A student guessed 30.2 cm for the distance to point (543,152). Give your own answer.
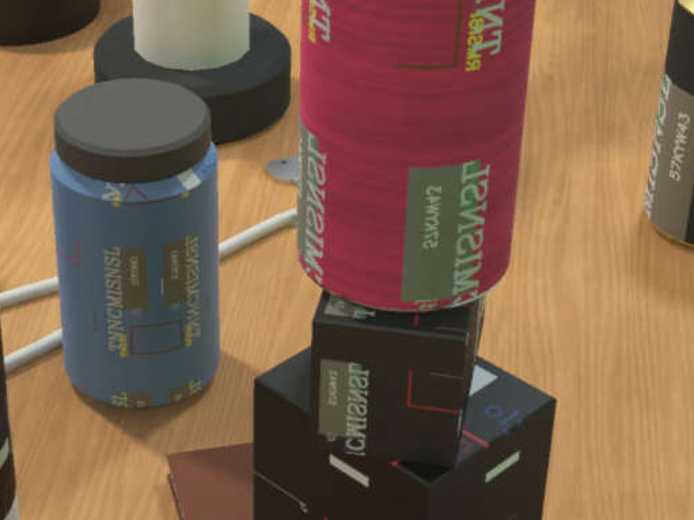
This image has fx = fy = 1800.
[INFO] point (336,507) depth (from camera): 58.8 cm
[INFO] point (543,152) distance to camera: 93.2 cm
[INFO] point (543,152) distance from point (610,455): 24.4 cm
